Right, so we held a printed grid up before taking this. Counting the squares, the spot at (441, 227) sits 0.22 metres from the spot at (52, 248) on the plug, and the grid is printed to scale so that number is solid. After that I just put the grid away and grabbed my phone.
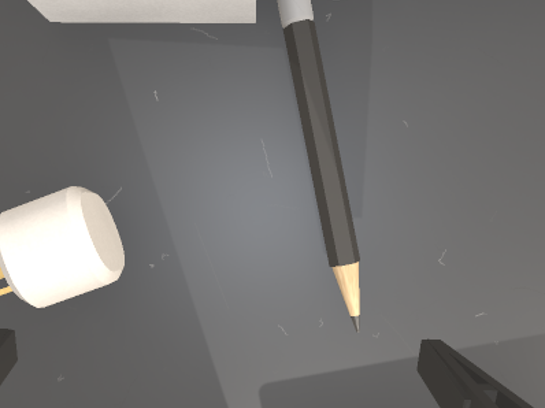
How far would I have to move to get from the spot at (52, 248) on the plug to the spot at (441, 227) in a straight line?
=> I get 0.22 metres.
